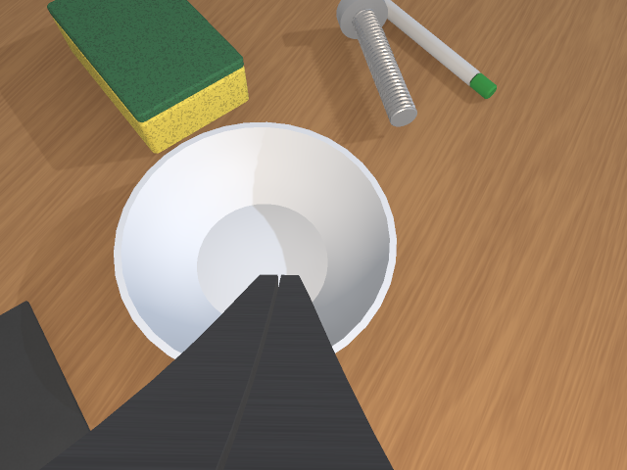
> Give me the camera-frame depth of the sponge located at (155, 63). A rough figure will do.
Depth: 24cm.
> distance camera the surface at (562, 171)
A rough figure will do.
Maybe 26cm.
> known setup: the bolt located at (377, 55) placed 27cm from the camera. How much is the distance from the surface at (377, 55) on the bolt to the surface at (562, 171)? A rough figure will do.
It comes to 13cm.
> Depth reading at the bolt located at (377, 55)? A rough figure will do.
Based on your figure, 27cm.
